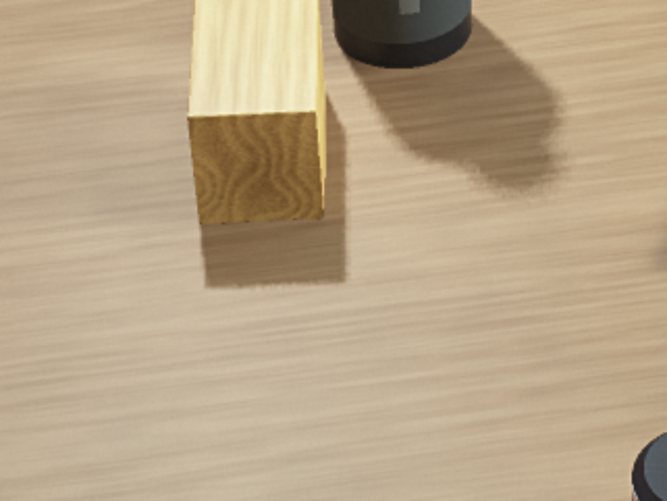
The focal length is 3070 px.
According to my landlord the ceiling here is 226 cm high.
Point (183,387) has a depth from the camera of 130.3 cm.
